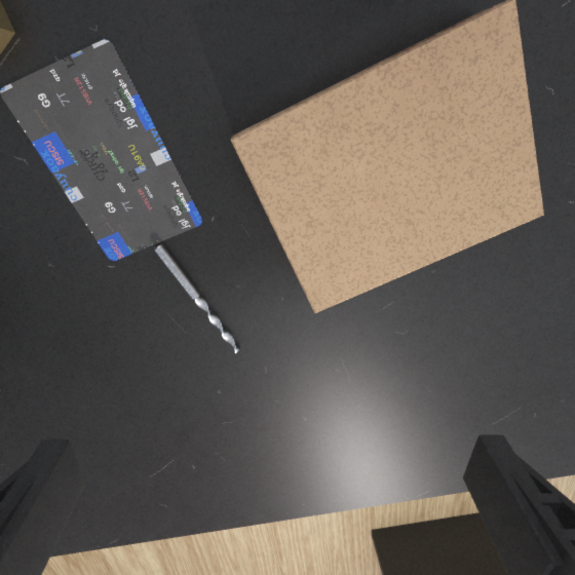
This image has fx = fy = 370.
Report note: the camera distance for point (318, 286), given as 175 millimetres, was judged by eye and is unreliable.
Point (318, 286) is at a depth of 182 millimetres.
